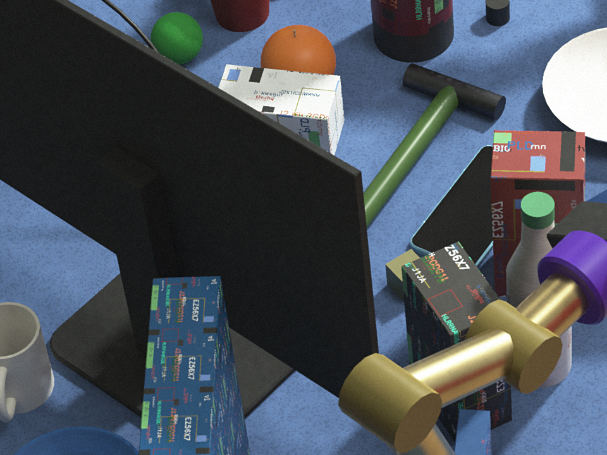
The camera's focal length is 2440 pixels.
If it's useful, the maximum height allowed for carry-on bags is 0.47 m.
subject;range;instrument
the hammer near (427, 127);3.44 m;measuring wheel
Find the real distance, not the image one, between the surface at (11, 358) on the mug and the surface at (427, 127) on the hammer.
Around 0.7 m.
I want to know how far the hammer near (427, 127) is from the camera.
3.44 m.
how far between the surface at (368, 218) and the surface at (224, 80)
Around 0.3 m.
